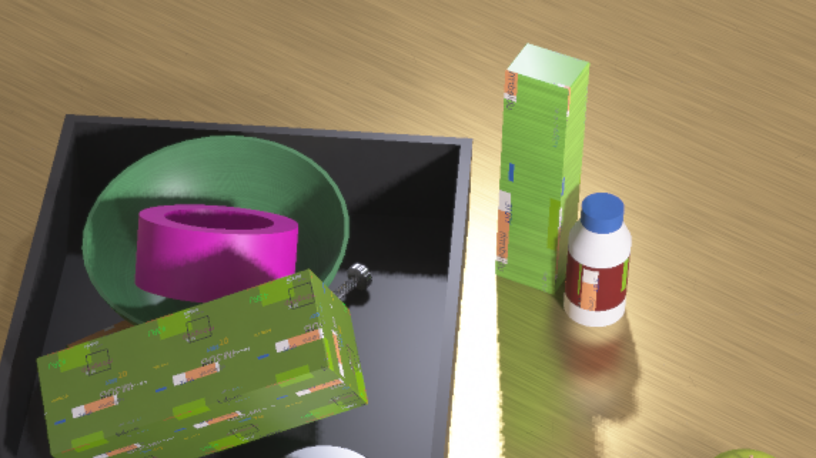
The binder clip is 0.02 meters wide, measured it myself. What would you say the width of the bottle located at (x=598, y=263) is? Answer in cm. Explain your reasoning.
Distance from the camera ≈ 196.6 cm
Opposite edges: (568, 257), (628, 262)
Size in pixels = sqrt((628 - 568)^2 + (262 - 257)^2) = 60 px
Focal length ≈ 2790 px
Actual size = distance from the camera * size in pixels / focal length = 196.6 * 60 / 2790 = 4.2 cm
